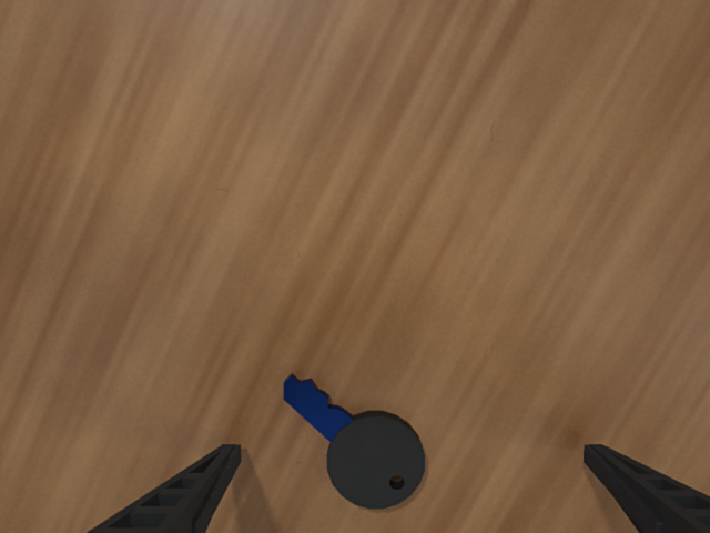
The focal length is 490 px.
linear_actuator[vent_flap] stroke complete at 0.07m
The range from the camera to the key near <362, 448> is 0.13m.
